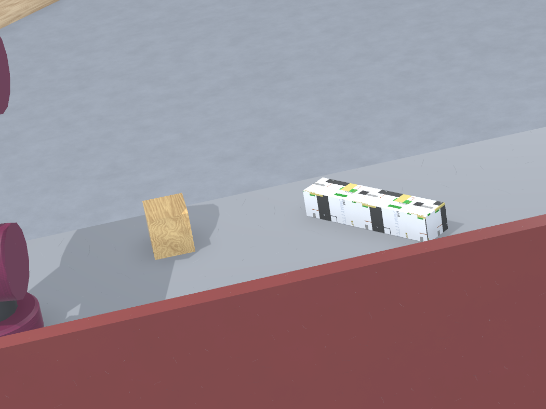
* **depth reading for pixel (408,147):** 415 cm.
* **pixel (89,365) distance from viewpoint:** 144 cm.
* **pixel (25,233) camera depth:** 403 cm.
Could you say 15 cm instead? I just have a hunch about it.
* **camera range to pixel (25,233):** 403 cm.
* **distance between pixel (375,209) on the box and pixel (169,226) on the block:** 26 cm.
